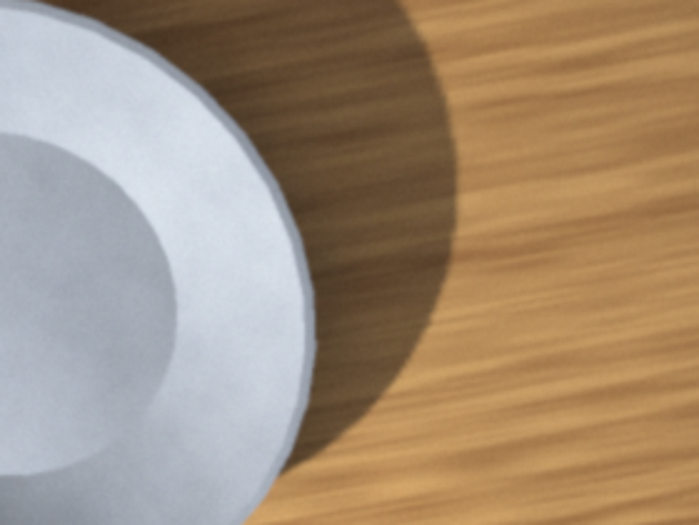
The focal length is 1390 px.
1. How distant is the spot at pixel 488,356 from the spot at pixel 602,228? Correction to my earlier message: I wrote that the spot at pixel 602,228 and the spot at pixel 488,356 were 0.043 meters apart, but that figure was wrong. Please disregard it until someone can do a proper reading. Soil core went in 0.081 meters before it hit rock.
Just about 0.052 meters.
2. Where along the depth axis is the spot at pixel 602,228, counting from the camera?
0.414 meters.
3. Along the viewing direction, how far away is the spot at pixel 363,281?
The camera is 0.417 meters from the spot at pixel 363,281.
